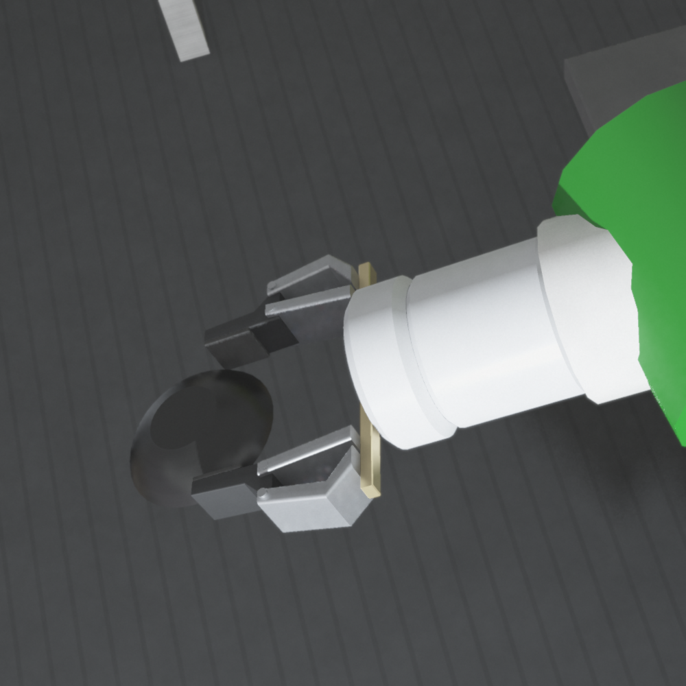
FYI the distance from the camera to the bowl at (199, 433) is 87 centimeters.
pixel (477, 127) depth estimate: 253.3 centimeters
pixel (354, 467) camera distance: 79.7 centimeters
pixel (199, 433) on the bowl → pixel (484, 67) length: 183.8 centimeters
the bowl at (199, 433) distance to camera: 87 centimeters
